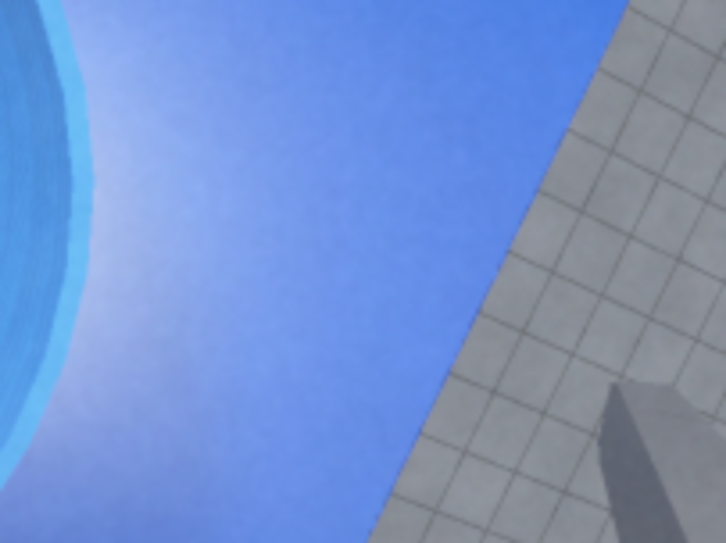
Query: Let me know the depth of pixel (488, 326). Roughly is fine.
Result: The depth is 114 centimetres.
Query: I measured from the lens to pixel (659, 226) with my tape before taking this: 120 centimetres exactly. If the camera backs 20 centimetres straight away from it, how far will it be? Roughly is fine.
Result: That comes to 140 centimetres.
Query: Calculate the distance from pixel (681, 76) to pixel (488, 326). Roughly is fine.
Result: Straight line: 21 centimetres.
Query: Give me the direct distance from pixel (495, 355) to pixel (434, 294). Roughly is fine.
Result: Straight line: 84 centimetres.
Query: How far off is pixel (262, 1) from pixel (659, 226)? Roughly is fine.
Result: It comes to 92 centimetres.
